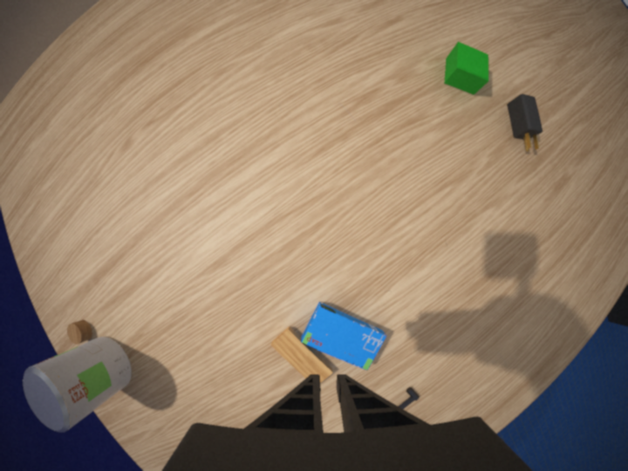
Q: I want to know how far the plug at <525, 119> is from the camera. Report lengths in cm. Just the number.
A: 25.6
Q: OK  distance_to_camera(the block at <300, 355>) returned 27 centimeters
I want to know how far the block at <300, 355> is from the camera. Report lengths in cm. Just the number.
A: 27
